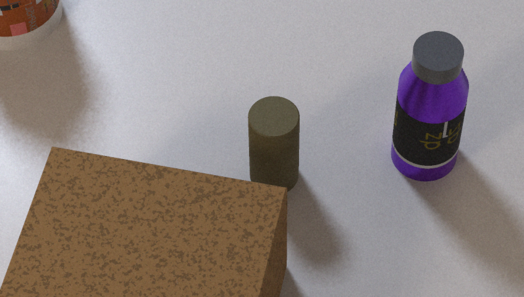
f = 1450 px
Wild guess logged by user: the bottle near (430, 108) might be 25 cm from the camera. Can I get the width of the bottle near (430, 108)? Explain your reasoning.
Distance ≈ 87.7 cm
Edges: (396, 101), (464, 110)
Size in the image = √((464 − 396)² + (110 − 101)²) = 69 px
Physical size = distance × size in the image / focal length = 87.7 × 69 / 1450 = 4.2 cm
